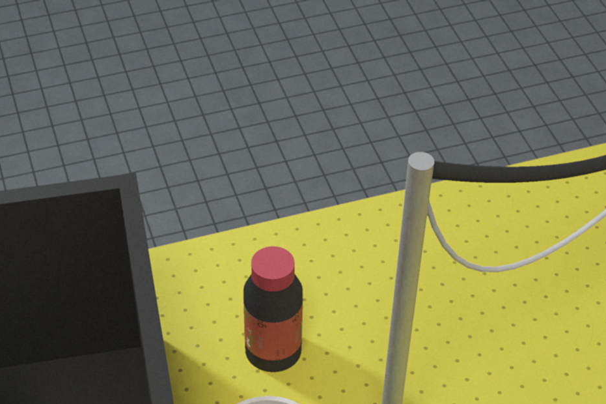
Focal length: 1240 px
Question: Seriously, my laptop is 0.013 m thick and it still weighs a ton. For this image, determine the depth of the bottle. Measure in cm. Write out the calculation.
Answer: Actual span ~ 4.1 cm
Edges: (243, 309), (302, 309)
Apparent span = 302 - 243 = 59 px
Distance from the camera = focal length * actual span / apparent span = 1240 * 4.1 / 59 = 86.2 cm
